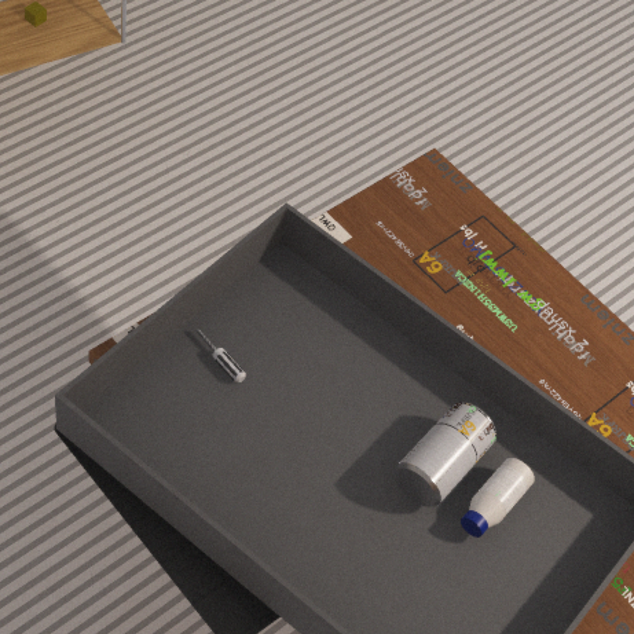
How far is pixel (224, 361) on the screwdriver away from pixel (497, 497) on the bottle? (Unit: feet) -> approx. 1.2 feet
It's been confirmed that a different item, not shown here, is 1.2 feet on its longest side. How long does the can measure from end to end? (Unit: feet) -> approx. 0.4 feet
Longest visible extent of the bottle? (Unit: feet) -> approx. 0.3 feet
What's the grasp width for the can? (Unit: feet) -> approx. 0.2 feet
